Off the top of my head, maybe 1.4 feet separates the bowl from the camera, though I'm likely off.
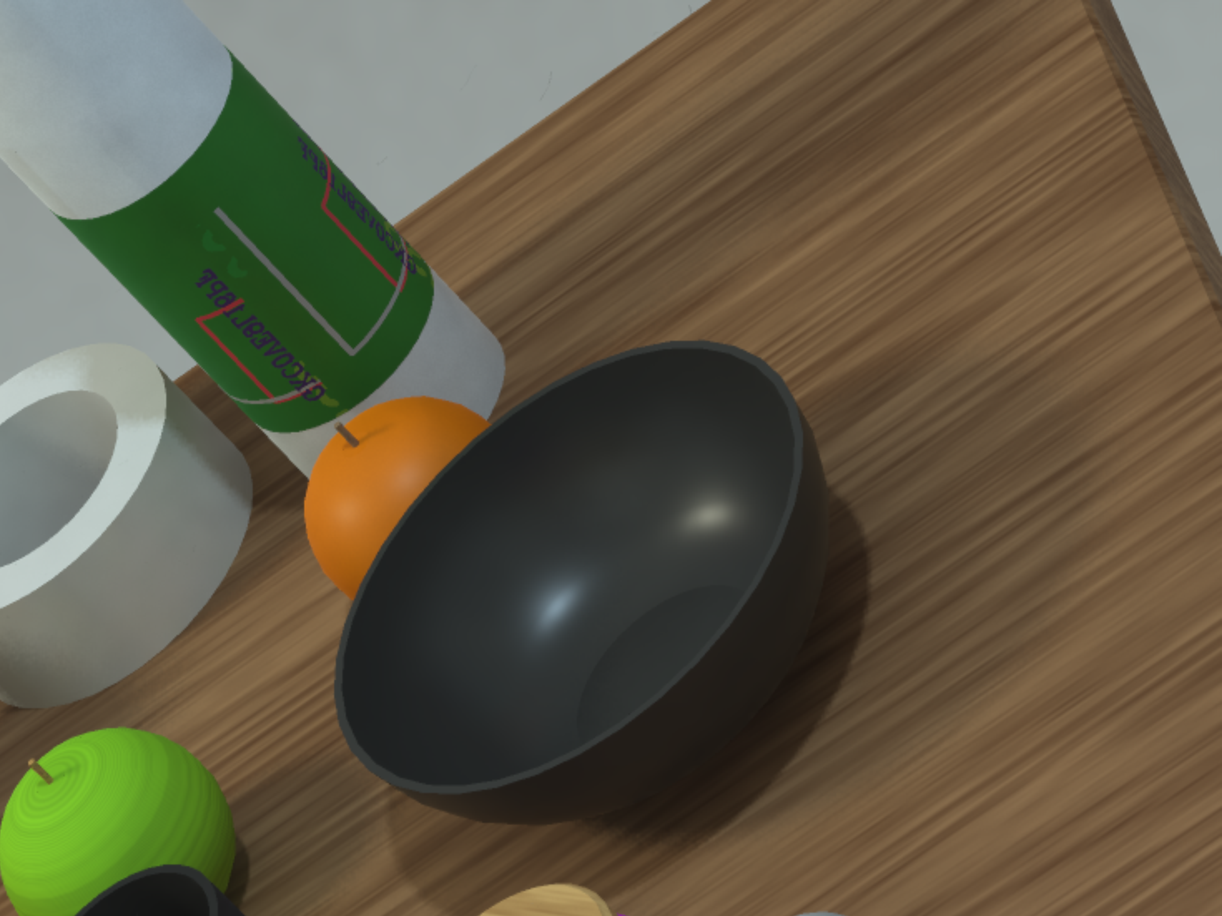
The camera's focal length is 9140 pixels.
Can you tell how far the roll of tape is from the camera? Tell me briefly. The depth of the roll of tape is 9.8 feet.
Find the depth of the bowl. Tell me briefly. The range from the camera to the bowl is 9.3 feet.
